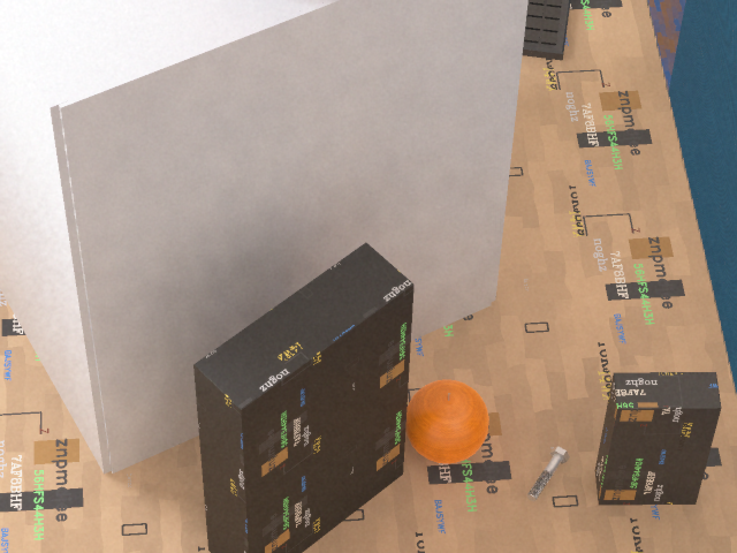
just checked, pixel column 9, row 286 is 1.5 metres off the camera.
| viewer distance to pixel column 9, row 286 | 1.5 metres. |
